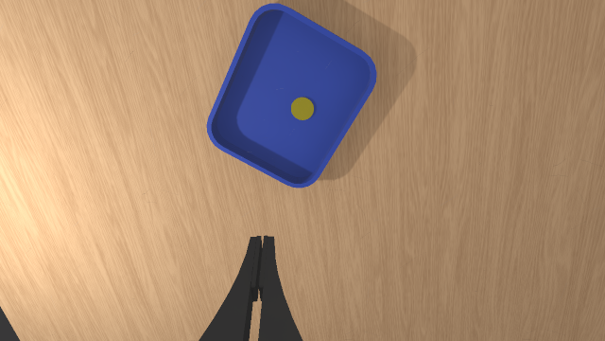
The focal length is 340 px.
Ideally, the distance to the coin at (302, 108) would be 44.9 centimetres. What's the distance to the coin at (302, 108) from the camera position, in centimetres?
37.9
